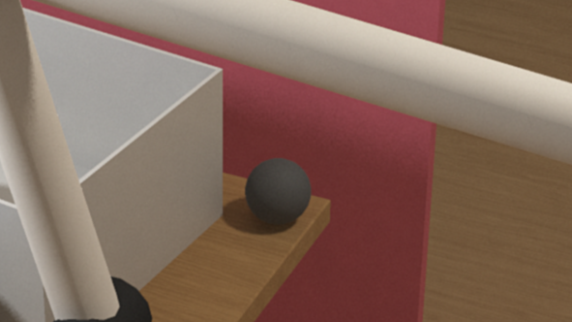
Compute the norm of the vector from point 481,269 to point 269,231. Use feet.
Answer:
4.6ft.
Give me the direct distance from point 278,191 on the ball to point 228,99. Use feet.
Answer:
1.5ft.
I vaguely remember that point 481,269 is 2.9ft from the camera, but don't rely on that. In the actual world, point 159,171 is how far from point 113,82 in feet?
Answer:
0.6ft.
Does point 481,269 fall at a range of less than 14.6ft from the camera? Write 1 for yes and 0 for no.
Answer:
1
